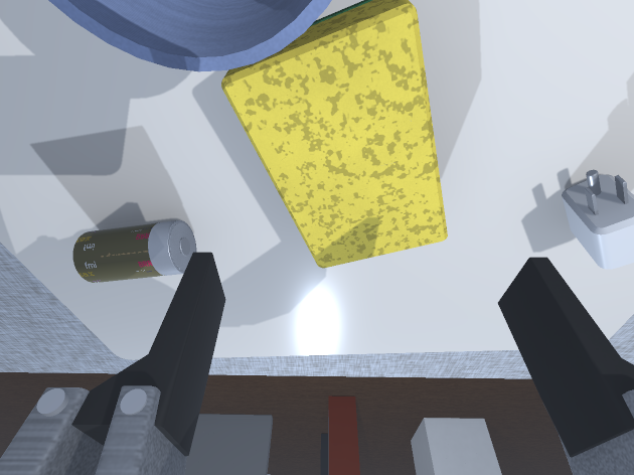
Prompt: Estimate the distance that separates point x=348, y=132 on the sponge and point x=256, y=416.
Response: Approx. 281 centimeters.

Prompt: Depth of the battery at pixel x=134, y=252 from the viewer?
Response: Approx. 19.4 centimeters.

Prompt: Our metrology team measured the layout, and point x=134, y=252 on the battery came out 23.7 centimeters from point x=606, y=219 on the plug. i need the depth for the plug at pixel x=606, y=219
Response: Approx. 15.8 centimeters.

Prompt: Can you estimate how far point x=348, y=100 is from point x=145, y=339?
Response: Approx. 28.2 centimeters.

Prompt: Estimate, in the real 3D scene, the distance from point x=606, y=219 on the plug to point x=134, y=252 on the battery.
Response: 23.7 centimeters.

